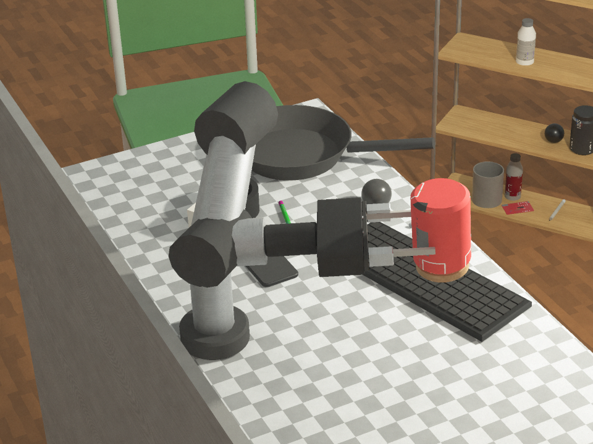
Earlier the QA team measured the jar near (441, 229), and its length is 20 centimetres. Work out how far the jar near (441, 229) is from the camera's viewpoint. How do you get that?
Real size = 20.0 cm (your figure)
Edge pixels: (439, 178), (444, 281)
Size in the image = √((444 − 439)² + (281 − 178)²) = 103 px
Focal length ≈ 1390 px
Depth = focal length × real size / size in the image = 1390 × 20.0 / 103 = 269.9 cm
